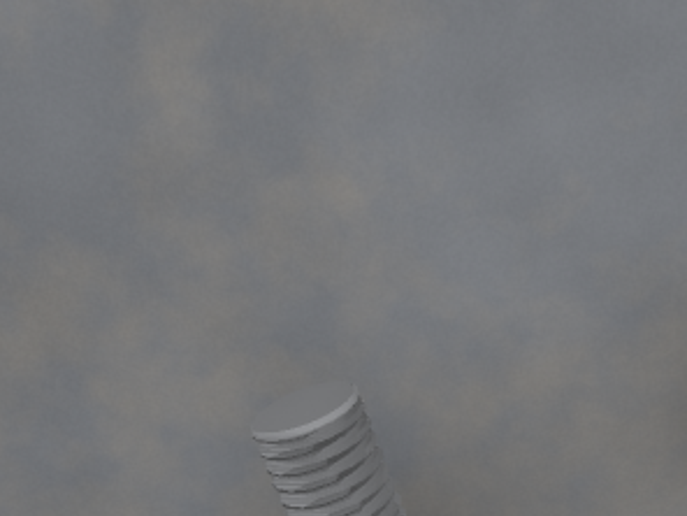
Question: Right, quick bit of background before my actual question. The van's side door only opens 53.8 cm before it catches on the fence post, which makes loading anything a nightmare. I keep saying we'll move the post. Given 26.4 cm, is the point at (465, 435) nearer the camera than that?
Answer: Yes

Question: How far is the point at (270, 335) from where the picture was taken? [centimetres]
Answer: 16.6 cm

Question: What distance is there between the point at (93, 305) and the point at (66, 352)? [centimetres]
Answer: 1.1 cm

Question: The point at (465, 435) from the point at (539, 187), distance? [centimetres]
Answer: 5.1 cm

